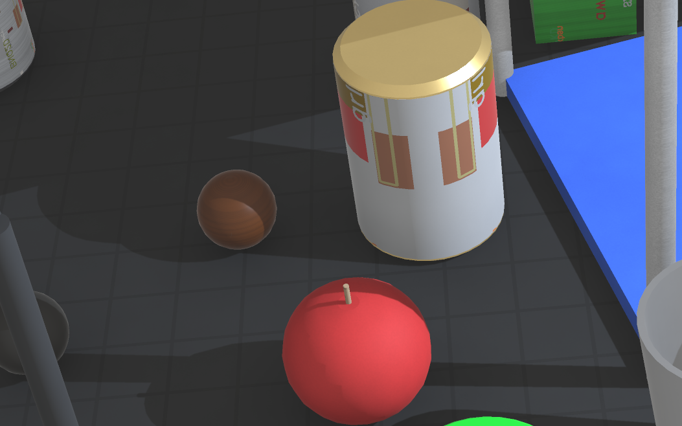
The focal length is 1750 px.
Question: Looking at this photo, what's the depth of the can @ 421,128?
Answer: 798 millimeters

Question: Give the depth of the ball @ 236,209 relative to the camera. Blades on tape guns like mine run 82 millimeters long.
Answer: 855 millimeters

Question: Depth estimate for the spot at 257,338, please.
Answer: 835 millimeters

